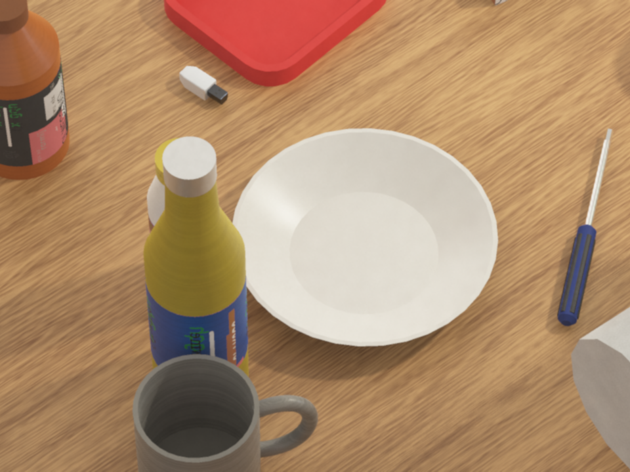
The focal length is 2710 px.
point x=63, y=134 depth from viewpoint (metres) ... 1.8
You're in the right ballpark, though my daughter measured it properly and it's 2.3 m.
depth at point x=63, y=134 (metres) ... 2.3
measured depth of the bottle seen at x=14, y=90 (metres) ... 2.2
